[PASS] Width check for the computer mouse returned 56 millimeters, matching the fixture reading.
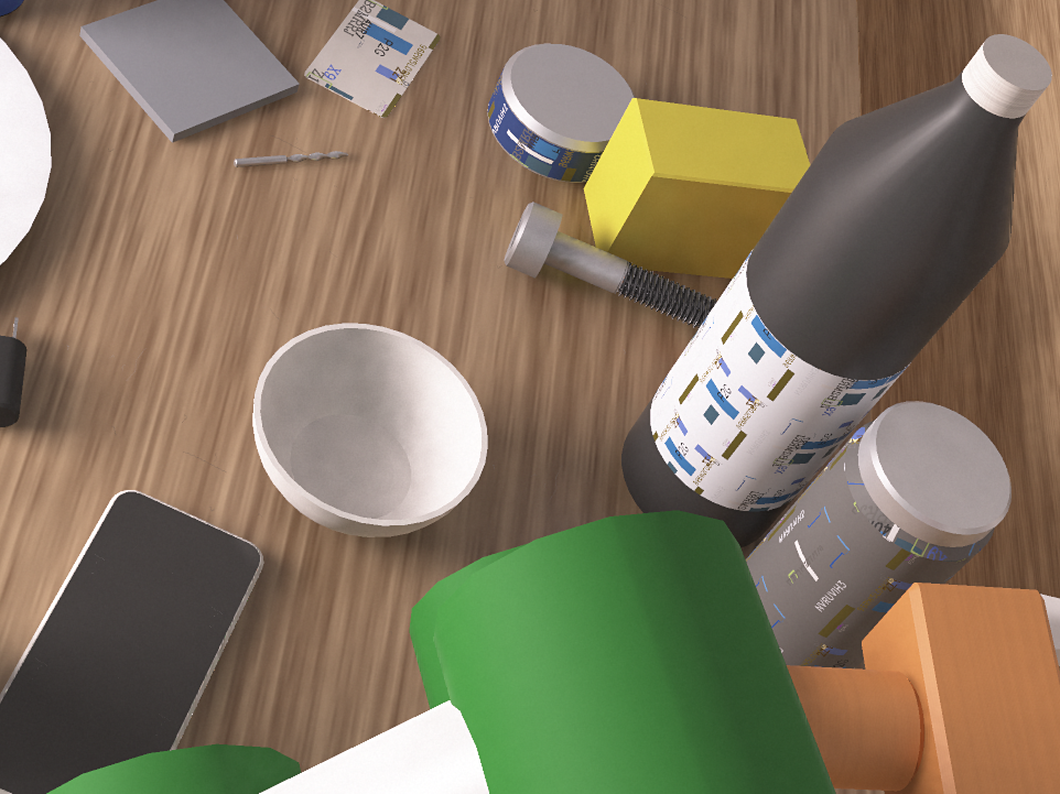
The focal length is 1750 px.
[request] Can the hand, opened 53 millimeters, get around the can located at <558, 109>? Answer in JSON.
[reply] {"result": false}
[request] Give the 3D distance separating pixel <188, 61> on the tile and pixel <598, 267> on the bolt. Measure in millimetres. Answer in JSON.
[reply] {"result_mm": 255}
